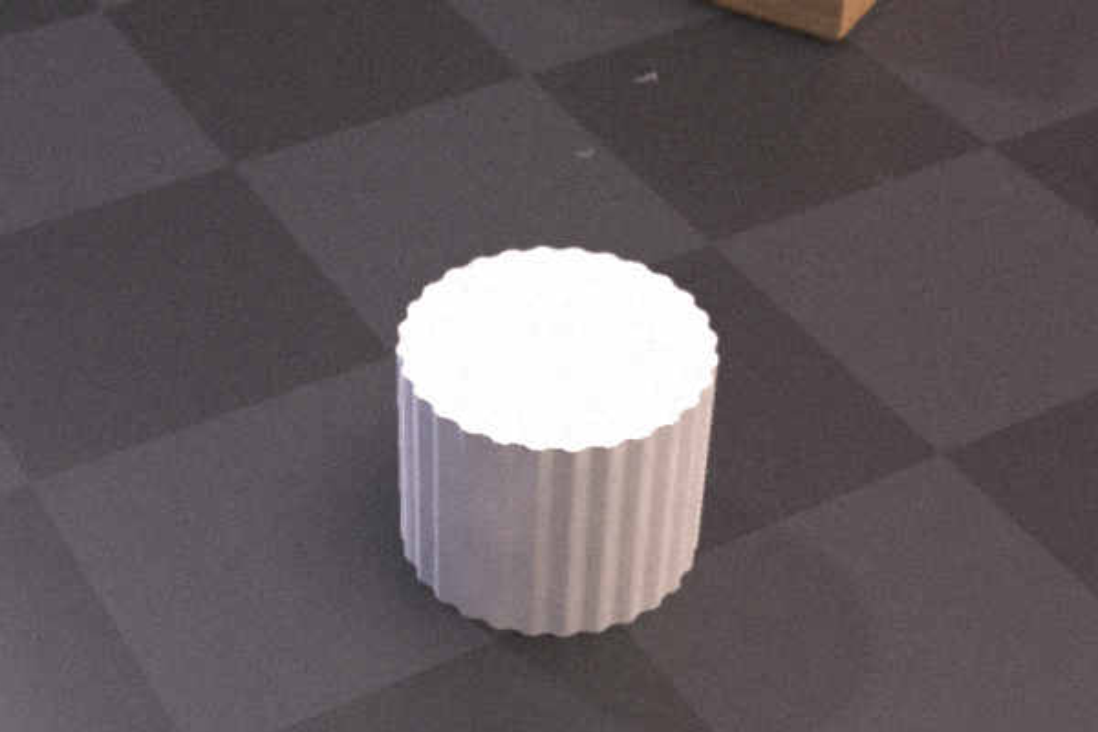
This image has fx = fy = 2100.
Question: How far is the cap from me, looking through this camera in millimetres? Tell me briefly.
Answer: Approximately 210 millimeters.

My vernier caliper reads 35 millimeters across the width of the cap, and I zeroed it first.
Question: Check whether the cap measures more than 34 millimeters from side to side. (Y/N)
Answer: Y

